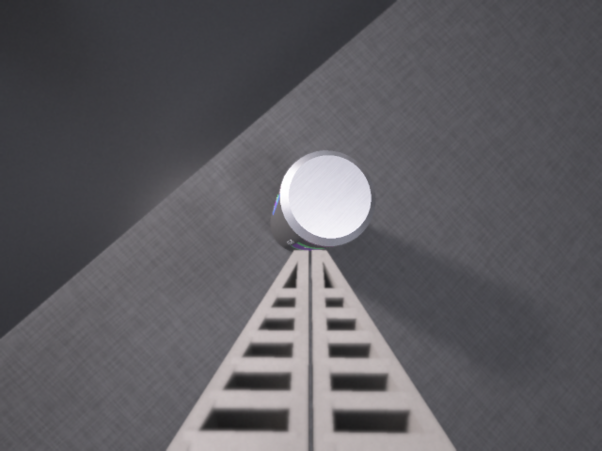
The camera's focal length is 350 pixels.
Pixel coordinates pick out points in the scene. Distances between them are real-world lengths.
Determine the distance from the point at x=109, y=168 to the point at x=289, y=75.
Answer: About 25.9 inches.
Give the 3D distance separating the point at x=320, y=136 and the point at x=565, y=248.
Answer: Looks like 10.7 inches.
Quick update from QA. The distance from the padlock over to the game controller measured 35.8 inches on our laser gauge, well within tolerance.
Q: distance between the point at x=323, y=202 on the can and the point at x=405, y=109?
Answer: Straight line: 8.3 inches.
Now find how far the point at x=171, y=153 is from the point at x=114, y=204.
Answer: I get 9.2 inches.
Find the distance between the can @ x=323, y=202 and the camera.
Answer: Close to 7.2 inches.
